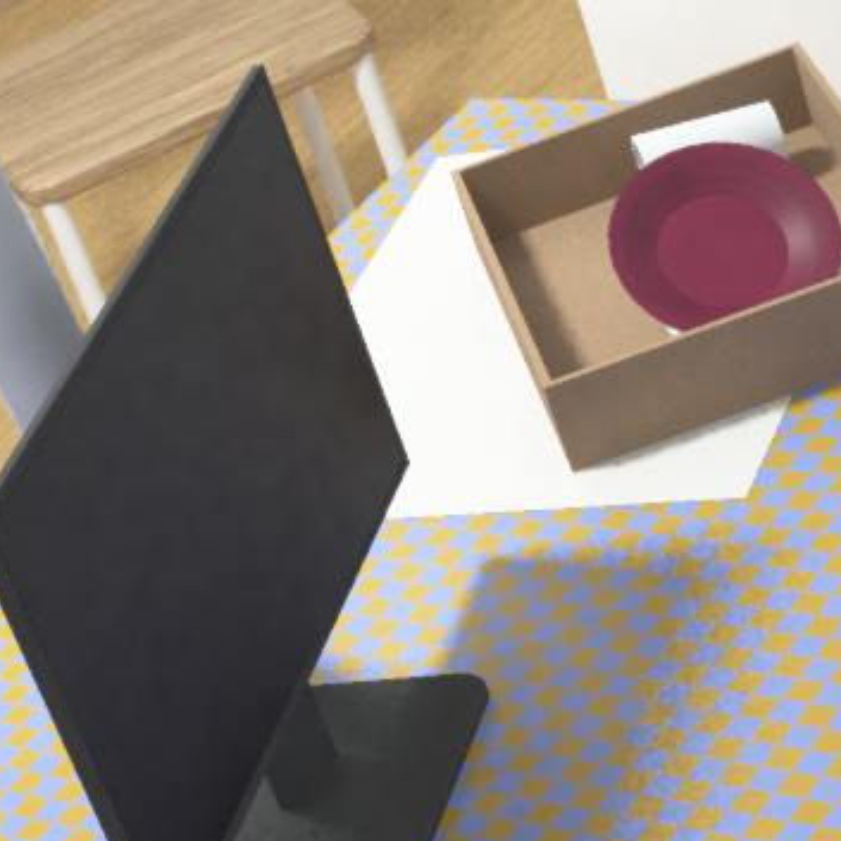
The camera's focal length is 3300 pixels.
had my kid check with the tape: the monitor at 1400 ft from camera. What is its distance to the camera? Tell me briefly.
Roughly 6.8 ft. The 1400 ft figure must have the wrong number or unit.
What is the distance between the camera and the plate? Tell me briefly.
Around 8.2 ft.
